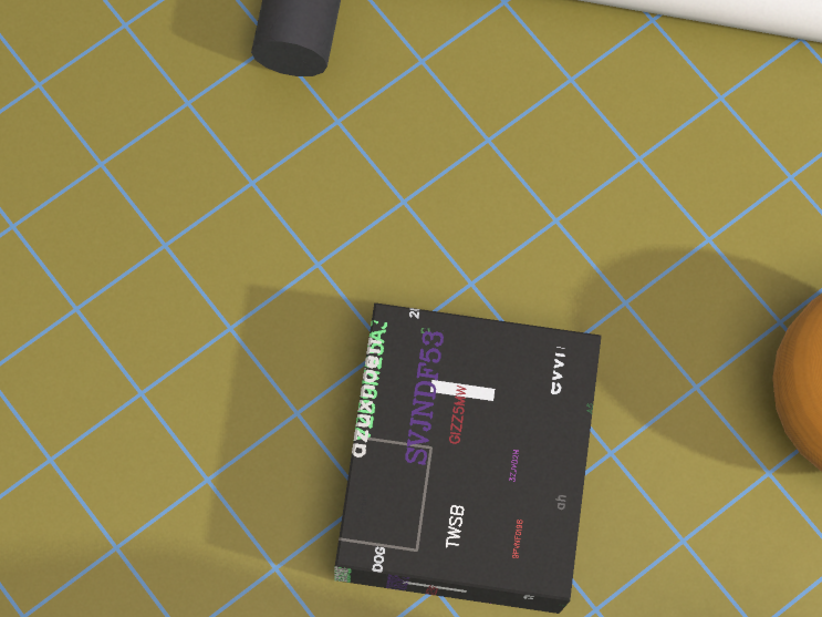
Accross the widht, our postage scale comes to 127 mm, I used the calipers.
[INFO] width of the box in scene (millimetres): 74
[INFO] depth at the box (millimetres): 590
